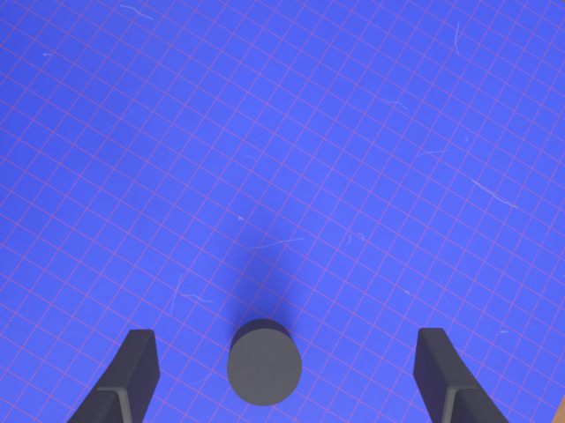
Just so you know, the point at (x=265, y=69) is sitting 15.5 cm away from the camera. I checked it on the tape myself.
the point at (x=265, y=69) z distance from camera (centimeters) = 15.5
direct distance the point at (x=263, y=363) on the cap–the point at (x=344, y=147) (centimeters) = 8.1
